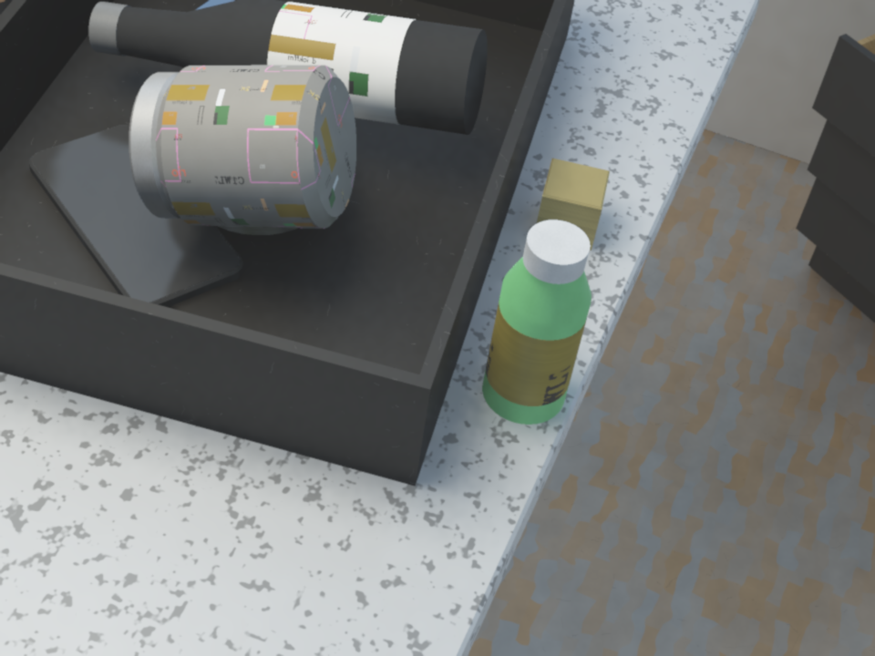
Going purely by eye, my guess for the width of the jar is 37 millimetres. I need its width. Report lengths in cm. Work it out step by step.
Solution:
Depth ≈ 70.9 cm
Endpoints: (242, 66), (242, 226)
Span in the image = 226 - 66 = 160 px
Focal length ≈ 1400 px
Real span = depth * span in the image / focal length = 70.9 * 160 / 1400 = 8.1 cm
